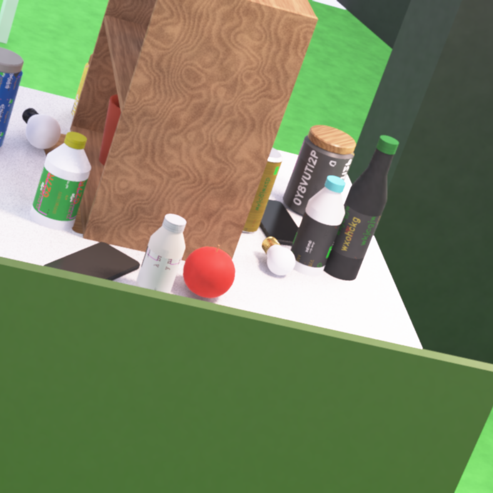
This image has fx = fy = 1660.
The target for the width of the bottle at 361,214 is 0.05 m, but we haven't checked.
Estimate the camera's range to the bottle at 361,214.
2.52 m
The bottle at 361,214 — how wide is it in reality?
0.06 m
